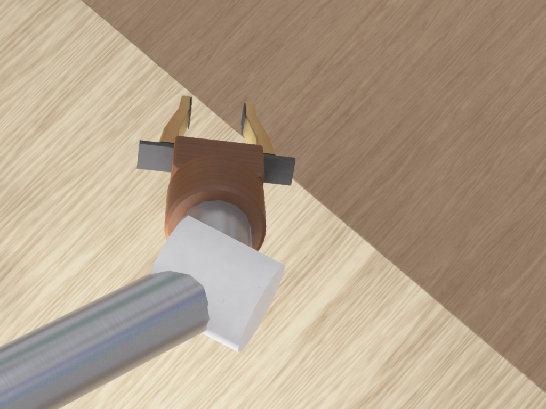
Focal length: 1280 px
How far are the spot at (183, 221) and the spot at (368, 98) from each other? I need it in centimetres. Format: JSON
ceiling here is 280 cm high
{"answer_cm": 136.4}
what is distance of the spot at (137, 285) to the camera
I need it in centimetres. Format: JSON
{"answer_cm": 83.6}
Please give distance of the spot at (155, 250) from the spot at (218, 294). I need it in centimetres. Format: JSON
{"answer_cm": 52.9}
